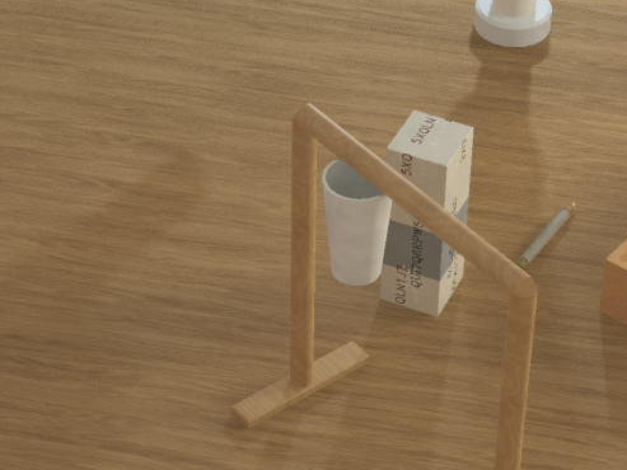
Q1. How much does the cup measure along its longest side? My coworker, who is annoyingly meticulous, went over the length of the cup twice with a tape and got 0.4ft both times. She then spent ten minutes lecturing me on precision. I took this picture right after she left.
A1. 0.4ft

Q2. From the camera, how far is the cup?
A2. 7.7ft

